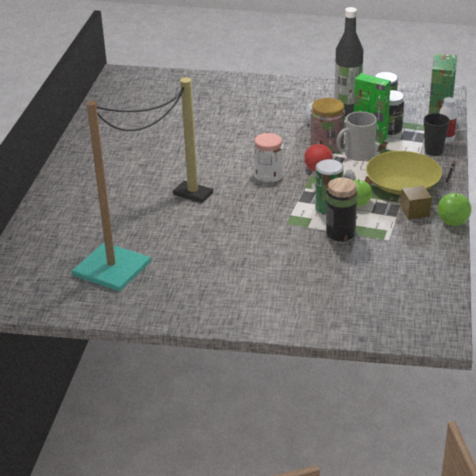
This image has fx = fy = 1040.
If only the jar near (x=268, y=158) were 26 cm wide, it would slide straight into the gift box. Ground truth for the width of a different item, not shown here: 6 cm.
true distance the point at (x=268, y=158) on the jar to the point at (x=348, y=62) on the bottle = 42 cm
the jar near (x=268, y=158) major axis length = 12 cm
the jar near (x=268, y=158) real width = 7 cm
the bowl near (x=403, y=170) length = 18 cm
